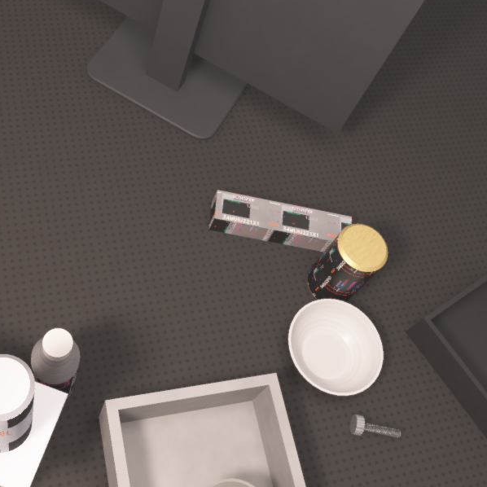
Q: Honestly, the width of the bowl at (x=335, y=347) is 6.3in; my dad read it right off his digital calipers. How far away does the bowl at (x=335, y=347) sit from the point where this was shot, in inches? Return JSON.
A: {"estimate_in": 48.5}
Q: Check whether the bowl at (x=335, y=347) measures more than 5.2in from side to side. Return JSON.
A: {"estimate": true}
